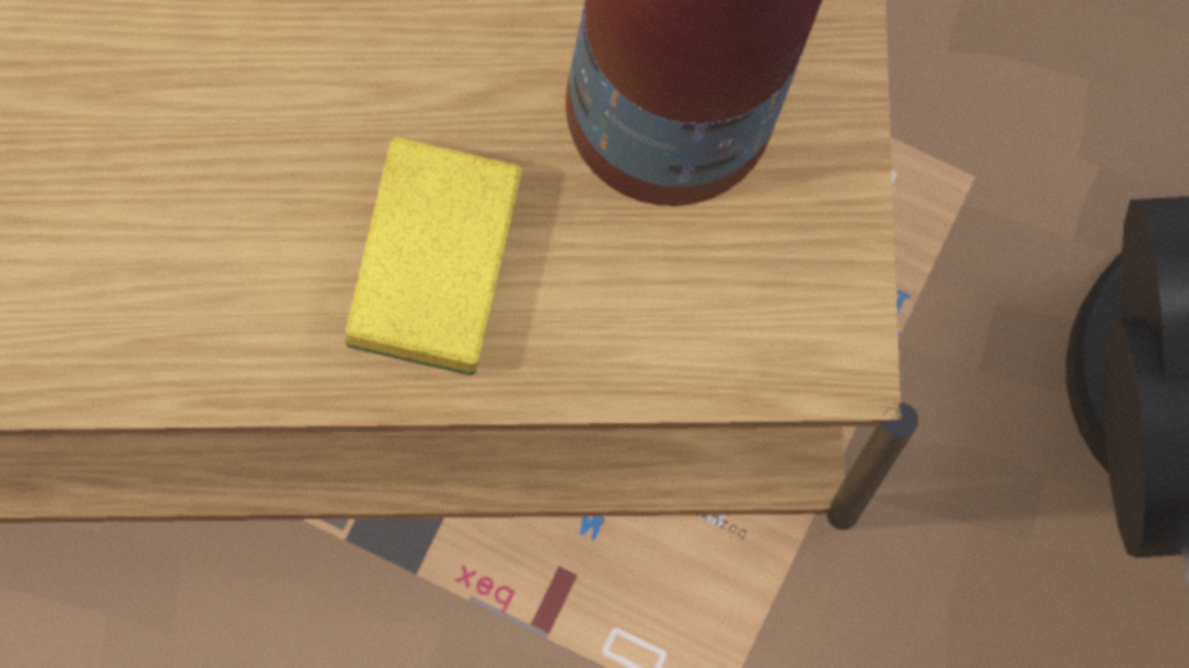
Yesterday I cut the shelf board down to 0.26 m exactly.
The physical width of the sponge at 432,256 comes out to 0.06 m.
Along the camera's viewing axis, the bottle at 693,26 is 2.11 m out.
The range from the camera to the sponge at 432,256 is 2.32 m.
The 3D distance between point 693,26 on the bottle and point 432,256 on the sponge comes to 0.25 m.
